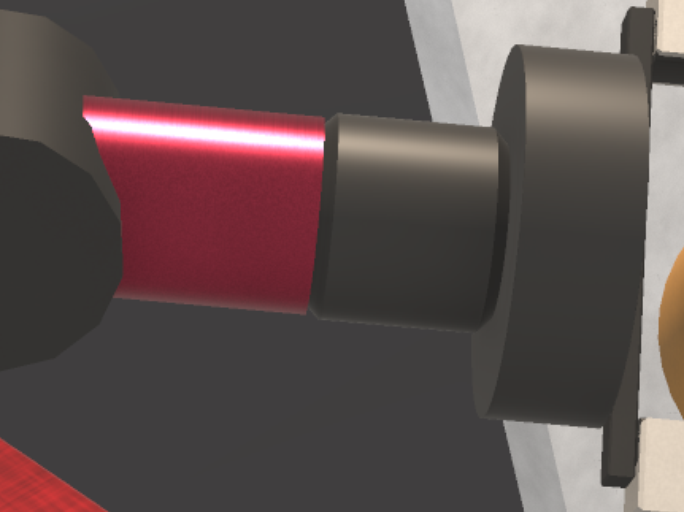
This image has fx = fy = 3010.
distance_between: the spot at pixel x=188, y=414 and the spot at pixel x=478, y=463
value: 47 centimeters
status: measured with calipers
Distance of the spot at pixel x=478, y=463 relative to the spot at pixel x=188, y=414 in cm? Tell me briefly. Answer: You said it's 47 centimeters.
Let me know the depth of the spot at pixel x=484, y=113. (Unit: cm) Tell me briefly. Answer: The camera is 263.5 centimeters from the spot at pixel x=484, y=113.
